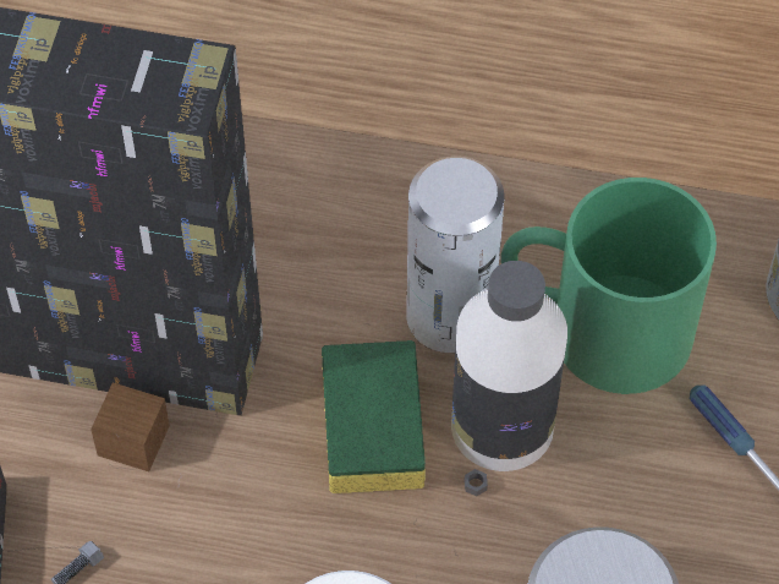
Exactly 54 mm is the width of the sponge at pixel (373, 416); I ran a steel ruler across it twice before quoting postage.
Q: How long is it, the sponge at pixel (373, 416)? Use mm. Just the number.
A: 89
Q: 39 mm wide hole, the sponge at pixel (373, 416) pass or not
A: no
